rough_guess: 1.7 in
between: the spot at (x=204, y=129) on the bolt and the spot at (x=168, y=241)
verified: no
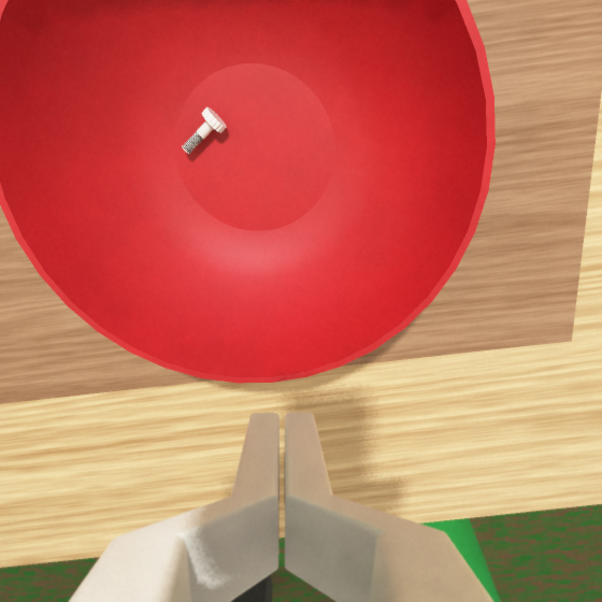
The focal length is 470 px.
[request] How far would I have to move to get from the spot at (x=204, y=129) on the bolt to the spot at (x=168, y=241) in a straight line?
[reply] Around 2.3 in, point to point.
